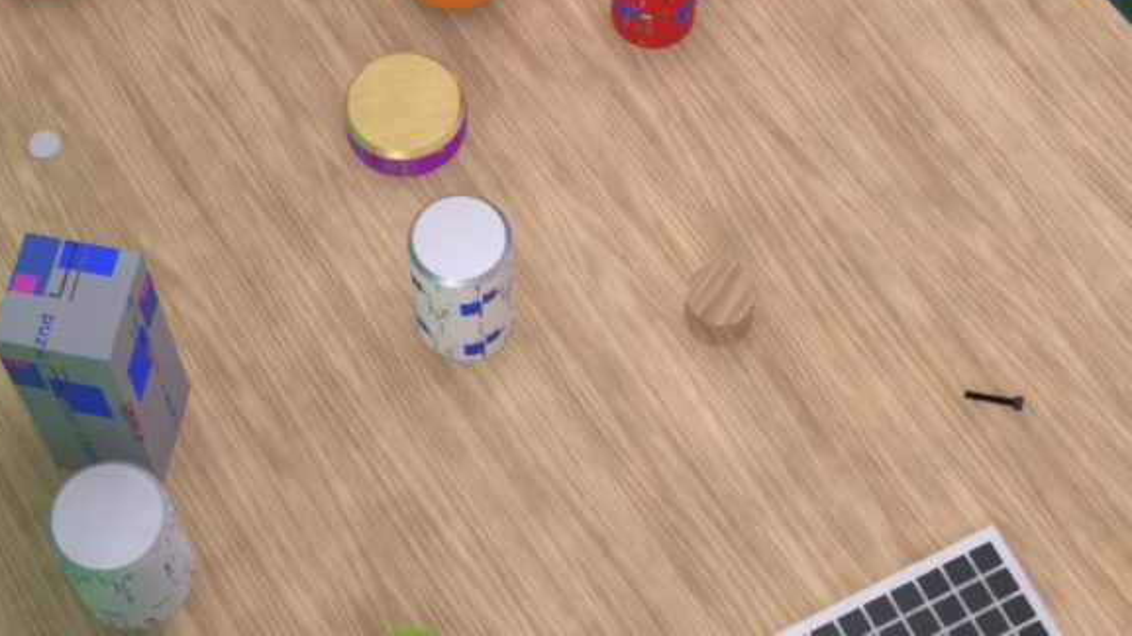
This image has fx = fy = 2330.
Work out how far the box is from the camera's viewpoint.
Roughly 1.33 meters.
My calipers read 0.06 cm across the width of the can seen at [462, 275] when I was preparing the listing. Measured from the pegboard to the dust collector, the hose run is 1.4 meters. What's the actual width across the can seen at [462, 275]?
0.06 cm can't be right. It looks like about 0.06 meters.
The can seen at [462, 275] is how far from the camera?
Roughly 1.44 meters.
